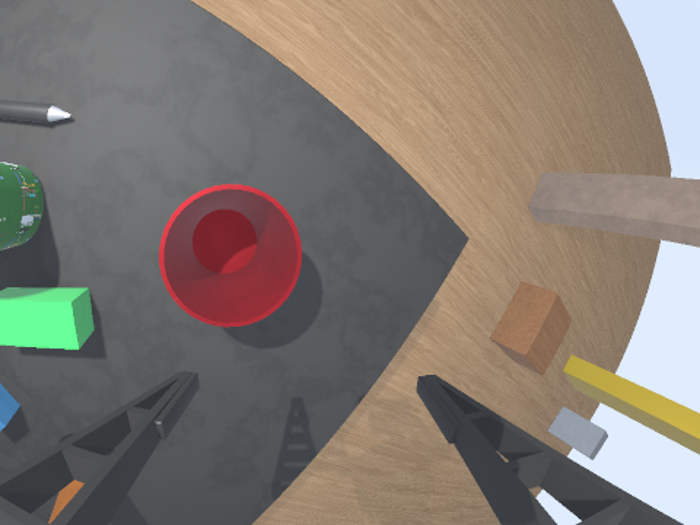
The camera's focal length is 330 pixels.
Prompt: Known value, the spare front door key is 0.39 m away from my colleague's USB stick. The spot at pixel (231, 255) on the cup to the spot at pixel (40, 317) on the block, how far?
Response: ~0.177 m

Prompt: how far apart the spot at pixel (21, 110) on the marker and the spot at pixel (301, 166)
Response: ~0.27 m

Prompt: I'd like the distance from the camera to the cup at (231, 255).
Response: ~0.269 m

